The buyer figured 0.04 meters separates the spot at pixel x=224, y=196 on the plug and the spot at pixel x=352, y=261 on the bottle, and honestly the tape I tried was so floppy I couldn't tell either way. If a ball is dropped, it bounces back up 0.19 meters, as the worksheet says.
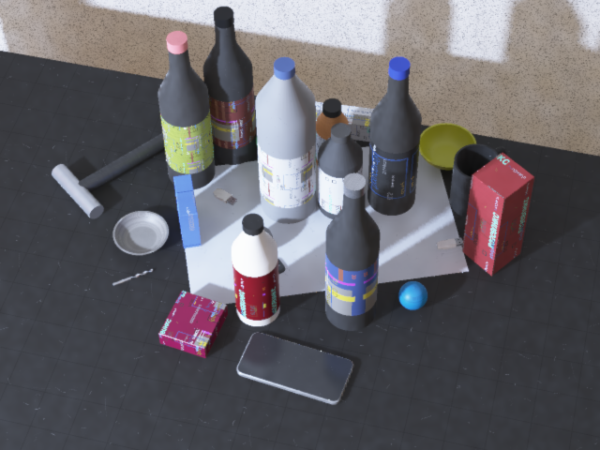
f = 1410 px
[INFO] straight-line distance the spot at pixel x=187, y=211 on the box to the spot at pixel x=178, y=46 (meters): 0.25
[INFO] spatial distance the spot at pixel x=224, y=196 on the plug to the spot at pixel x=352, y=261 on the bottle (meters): 0.36
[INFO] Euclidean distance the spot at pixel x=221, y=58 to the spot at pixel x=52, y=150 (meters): 0.37
